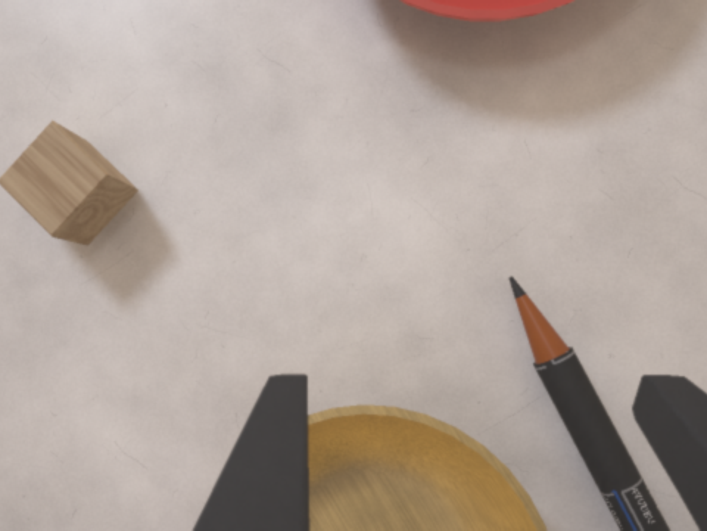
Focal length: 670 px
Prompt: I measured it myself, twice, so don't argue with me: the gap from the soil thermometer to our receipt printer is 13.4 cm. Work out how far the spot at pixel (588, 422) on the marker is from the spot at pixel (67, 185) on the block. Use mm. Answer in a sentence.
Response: A straight line from the spot at pixel (588, 422) on the marker to the spot at pixel (67, 185) on the block would be 196 millimeters long.

